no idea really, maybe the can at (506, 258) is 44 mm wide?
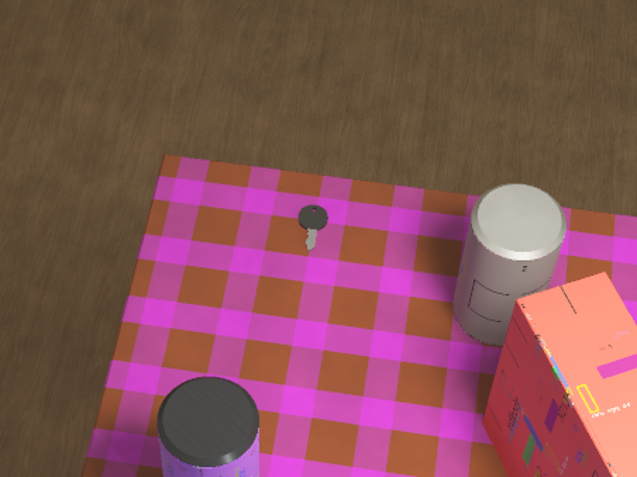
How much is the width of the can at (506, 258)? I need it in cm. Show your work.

Depth ≈ 103.8 cm
Edge pixels: (463, 253), (551, 275)
Apparent size = √((551 − 463)² + (275 − 253)²) = 91 px
Focal length ≈ 1470 px
Actual size = depth × apparent size ÷ focal length = 103.8 × 91 ÷ 1470 = 6.4 cm
